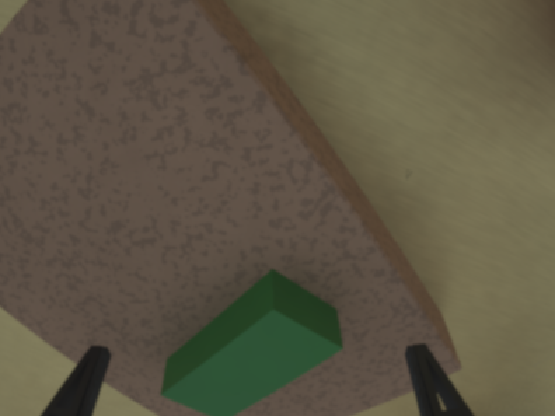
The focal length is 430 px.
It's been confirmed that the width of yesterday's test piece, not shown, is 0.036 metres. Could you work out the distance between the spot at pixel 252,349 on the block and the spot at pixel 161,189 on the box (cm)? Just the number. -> 4.8
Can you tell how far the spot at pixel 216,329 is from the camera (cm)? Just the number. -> 11.9
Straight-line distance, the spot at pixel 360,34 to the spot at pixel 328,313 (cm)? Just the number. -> 7.8
